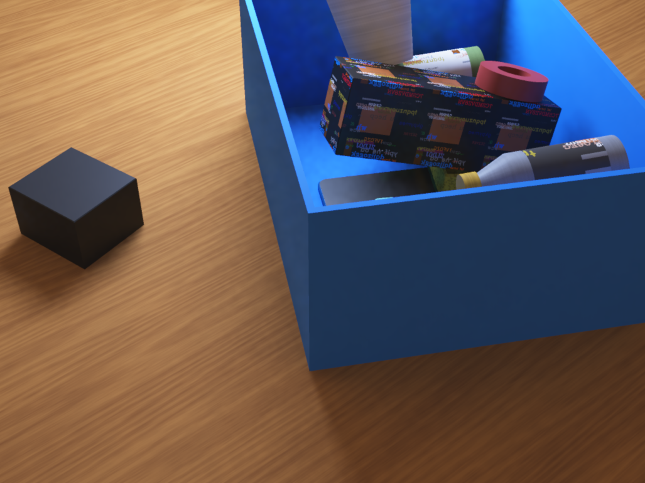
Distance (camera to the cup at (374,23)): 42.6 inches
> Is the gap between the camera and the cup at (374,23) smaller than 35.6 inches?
no
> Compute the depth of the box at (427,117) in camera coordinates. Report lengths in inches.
~41.2 inches
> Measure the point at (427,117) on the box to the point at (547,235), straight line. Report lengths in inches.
~8.7 inches
